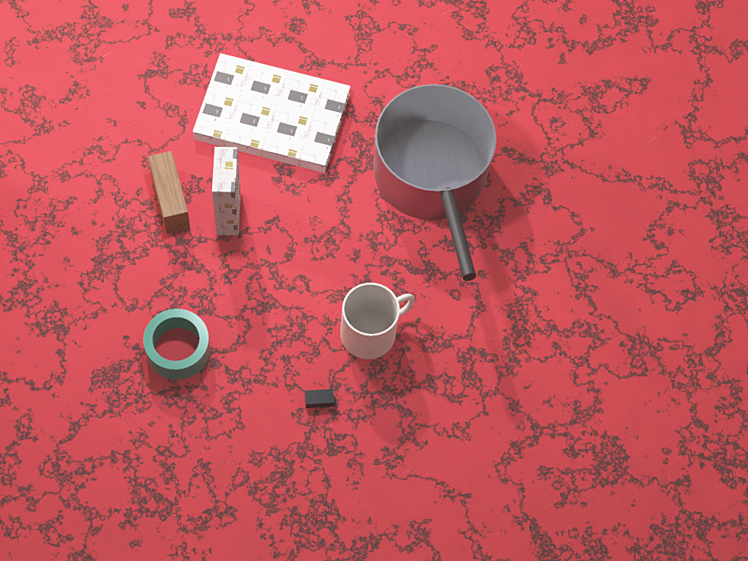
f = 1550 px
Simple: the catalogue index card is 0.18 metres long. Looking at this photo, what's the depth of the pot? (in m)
approximately 2.67 metres

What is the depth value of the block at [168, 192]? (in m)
approximately 2.58 metres

